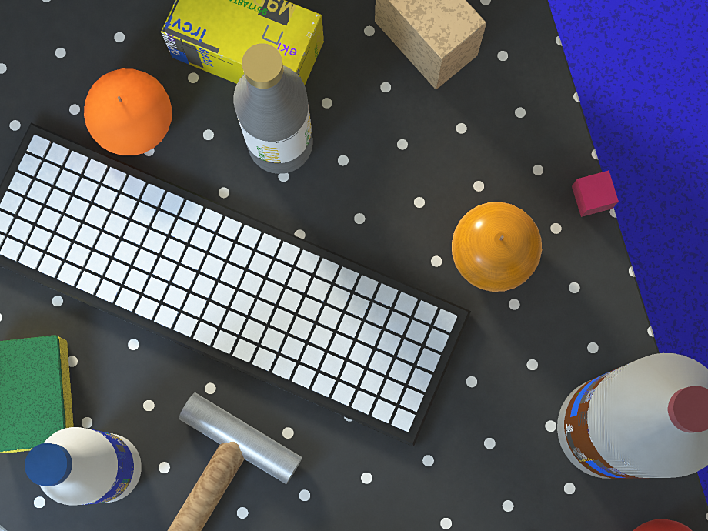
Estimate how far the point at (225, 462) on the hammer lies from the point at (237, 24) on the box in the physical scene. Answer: 38 centimeters
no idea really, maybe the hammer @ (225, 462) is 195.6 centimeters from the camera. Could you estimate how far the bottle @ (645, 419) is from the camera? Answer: 89.6 centimeters
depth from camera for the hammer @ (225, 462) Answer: 113.2 centimeters
